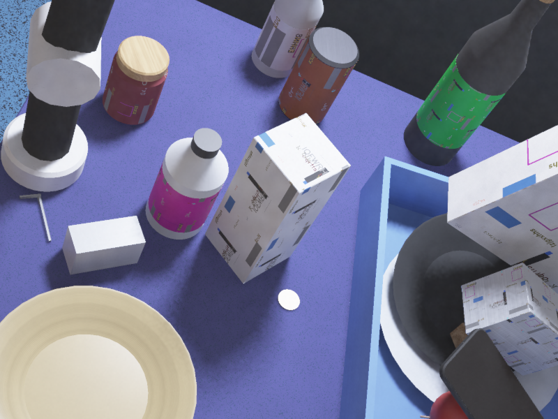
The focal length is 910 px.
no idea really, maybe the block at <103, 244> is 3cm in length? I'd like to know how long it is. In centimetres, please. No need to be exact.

9cm

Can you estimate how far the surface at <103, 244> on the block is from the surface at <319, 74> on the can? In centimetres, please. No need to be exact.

35cm

